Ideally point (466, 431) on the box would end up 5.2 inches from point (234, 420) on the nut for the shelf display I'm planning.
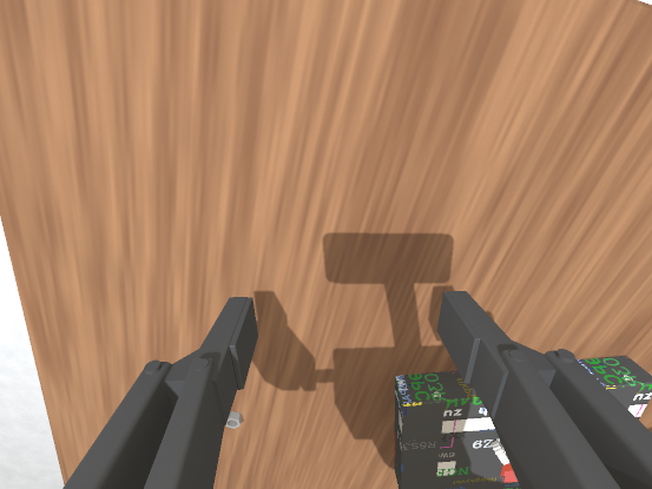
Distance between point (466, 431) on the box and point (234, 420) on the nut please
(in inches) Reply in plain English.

The distance is about 5.8 inches.

